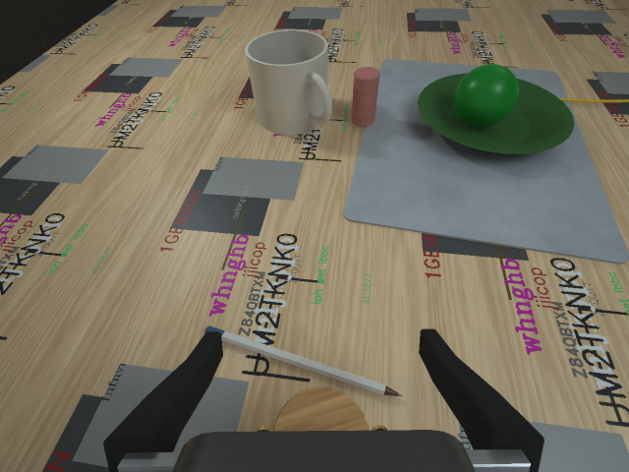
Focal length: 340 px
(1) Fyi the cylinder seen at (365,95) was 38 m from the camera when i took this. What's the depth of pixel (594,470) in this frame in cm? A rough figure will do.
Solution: The camera is 20 centimetres from pixel (594,470).
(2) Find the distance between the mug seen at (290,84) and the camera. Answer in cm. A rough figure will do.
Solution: 36 centimetres.
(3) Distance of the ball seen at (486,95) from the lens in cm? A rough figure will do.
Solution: The ball seen at (486,95) sits about 35 centimetres away.
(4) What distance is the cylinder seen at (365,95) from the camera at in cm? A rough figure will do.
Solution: 38 m can't be right. It looks like about 38 centimetres.
